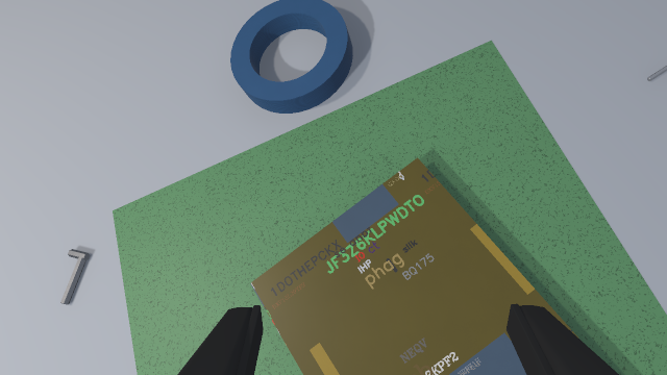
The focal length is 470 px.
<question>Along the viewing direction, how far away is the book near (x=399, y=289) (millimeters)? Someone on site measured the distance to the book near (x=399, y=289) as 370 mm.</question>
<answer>370 mm</answer>
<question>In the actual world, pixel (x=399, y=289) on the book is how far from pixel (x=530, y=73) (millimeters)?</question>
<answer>229 mm</answer>
